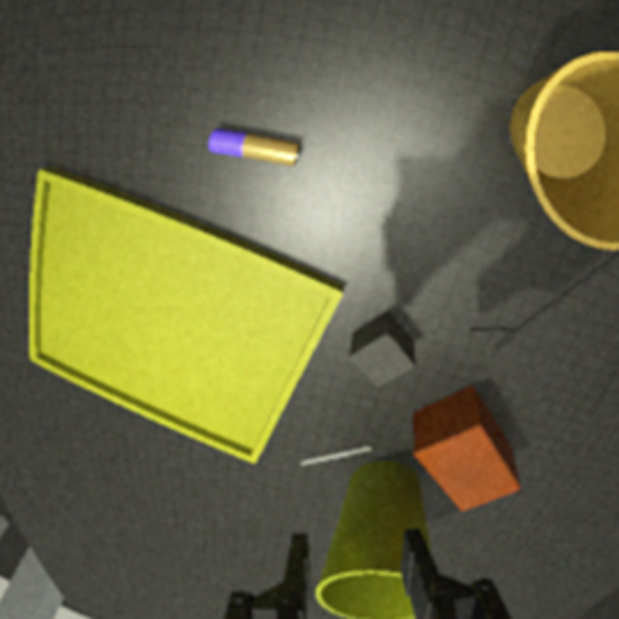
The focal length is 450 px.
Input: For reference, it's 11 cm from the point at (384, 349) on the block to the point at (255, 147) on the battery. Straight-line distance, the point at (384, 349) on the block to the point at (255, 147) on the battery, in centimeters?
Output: 11
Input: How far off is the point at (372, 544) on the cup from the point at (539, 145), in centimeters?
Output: 21.4
